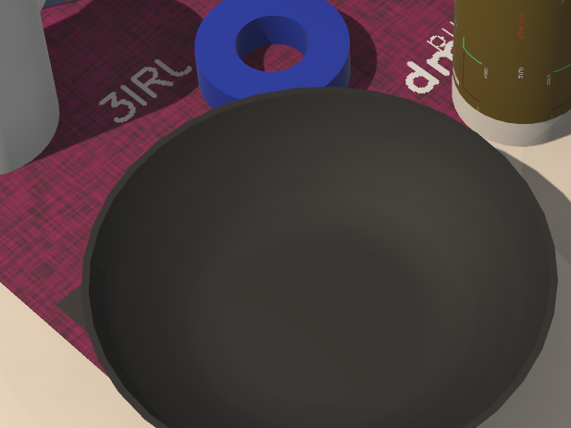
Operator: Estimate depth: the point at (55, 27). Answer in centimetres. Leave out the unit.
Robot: 95.1
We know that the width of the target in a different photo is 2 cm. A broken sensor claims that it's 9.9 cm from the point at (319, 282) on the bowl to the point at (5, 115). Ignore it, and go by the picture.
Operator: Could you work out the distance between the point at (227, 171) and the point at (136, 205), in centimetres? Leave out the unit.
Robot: 4.4
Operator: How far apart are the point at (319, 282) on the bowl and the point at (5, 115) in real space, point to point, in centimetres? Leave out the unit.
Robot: 14.8
